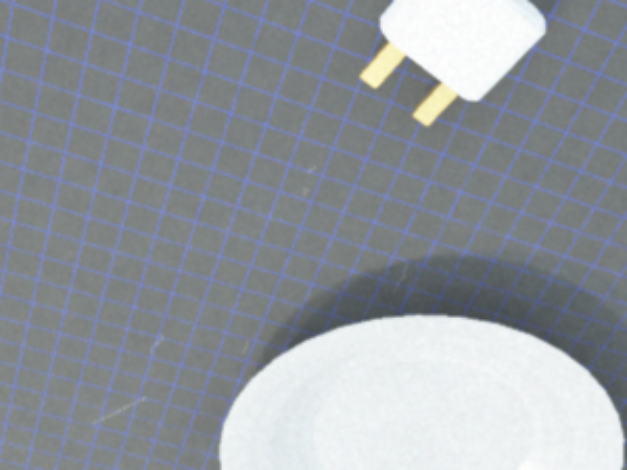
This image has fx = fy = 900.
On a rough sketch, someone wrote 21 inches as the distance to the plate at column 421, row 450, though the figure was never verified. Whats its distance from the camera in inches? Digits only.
15.9

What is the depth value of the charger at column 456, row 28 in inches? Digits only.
10.7

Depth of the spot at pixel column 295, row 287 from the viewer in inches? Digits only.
14.2

